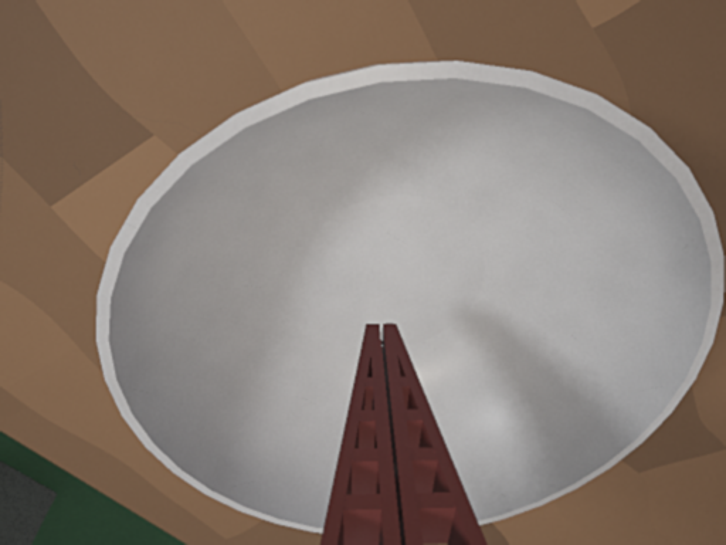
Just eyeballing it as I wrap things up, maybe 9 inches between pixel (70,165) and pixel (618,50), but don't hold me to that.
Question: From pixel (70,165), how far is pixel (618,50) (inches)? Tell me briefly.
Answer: Approximately 6.8 inches.

